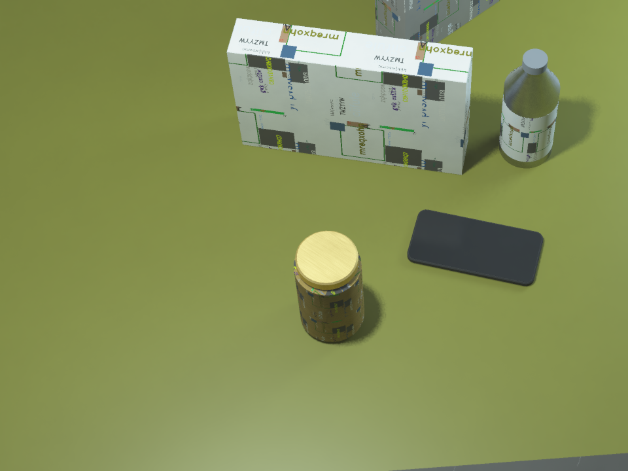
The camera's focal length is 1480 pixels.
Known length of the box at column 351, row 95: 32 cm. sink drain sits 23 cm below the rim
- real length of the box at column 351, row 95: 32 cm
